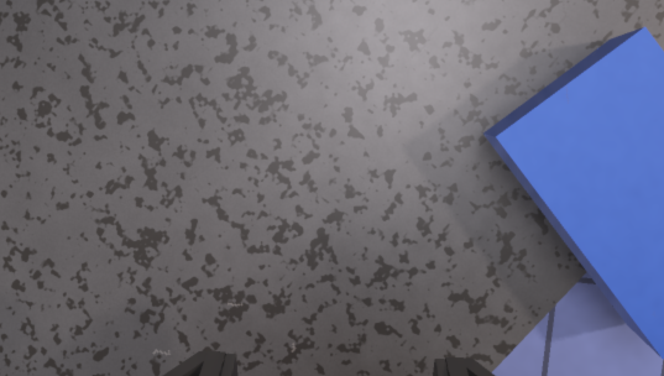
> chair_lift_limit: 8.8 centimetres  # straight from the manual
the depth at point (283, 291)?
The depth of point (283, 291) is 23 centimetres.
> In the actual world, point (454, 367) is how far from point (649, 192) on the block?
The segment joining point (649, 192) on the block and point (454, 367) has a length of 10 centimetres.
